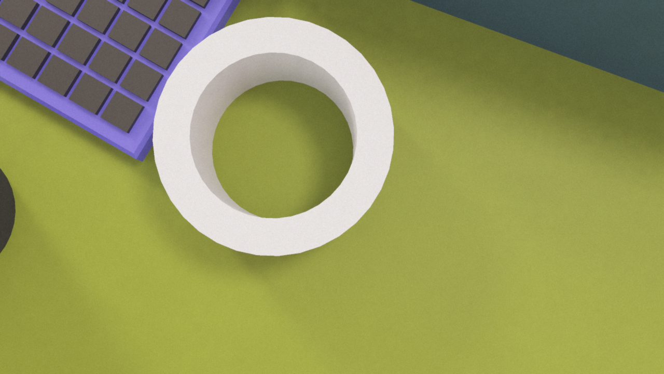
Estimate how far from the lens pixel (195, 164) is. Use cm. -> 25.6 cm.
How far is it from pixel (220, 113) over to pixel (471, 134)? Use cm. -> 13.5 cm.
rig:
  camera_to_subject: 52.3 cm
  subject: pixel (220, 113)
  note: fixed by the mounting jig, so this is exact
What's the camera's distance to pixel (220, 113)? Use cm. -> 52.3 cm.
